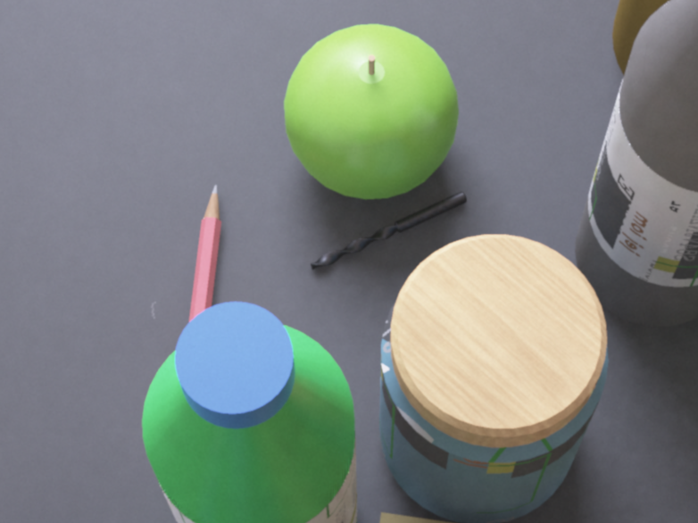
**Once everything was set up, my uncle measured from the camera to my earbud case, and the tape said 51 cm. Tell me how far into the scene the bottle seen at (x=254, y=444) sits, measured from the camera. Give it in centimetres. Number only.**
42.1

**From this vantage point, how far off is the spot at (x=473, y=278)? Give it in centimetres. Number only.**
48.8

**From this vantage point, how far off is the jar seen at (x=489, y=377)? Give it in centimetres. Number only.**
47.6

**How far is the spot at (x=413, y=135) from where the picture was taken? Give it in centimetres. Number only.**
57

